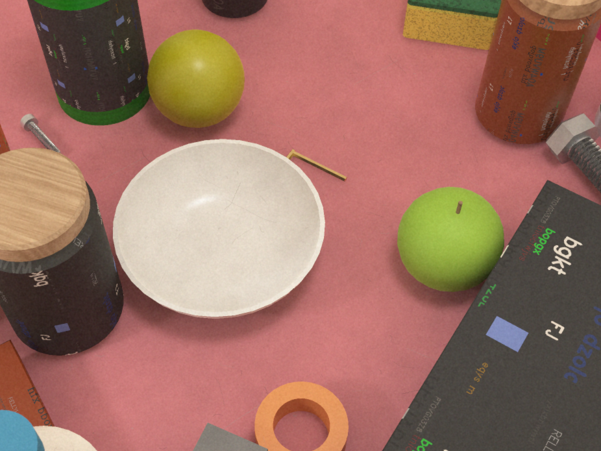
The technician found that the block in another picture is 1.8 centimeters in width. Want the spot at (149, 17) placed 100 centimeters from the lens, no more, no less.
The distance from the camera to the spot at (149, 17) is 72.1 centimeters.
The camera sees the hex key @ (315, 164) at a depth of 64.2 centimeters.
